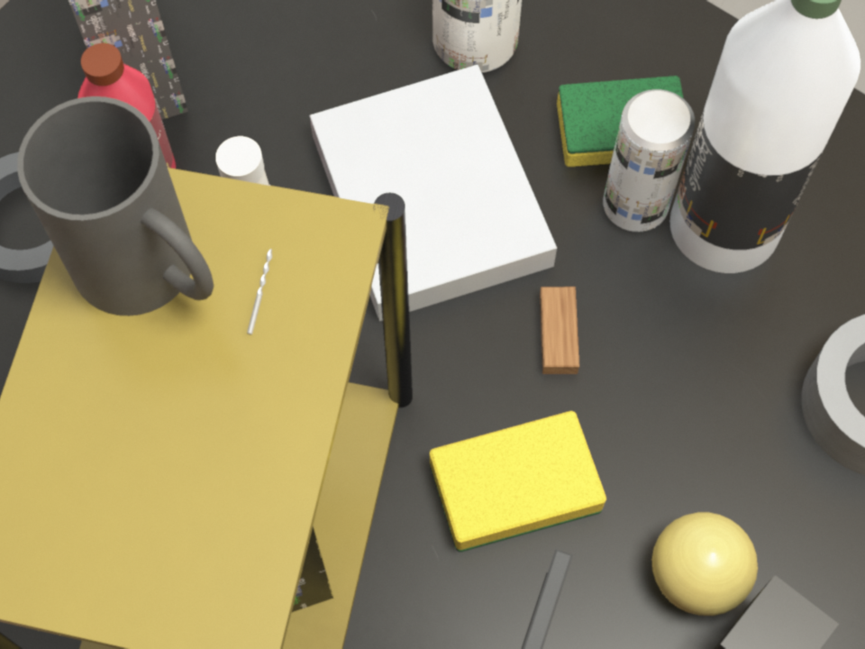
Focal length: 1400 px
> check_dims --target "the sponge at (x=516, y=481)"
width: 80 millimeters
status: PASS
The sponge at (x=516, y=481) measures 80 millimeters across.
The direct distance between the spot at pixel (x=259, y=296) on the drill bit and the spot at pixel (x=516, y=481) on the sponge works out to 332 millimeters.
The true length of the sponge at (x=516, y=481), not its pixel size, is 119 millimeters.
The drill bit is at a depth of 818 millimeters.
